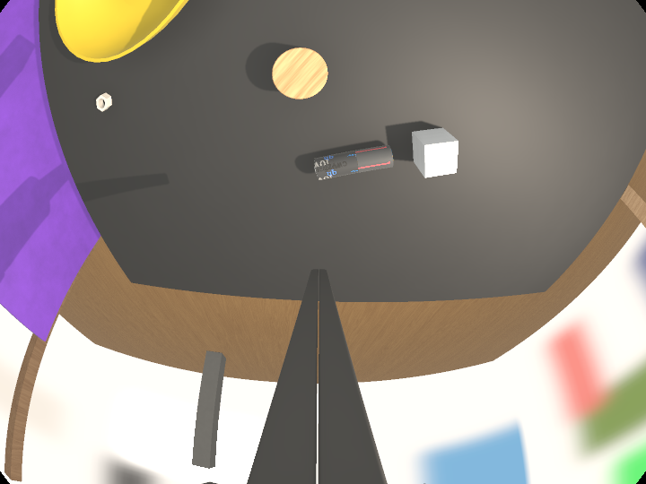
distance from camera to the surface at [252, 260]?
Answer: around 32.6 centimeters
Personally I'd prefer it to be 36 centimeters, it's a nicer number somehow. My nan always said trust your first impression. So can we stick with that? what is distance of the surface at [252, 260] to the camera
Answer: around 32.6 centimeters
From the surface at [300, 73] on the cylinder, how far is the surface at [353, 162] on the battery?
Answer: around 9 centimeters
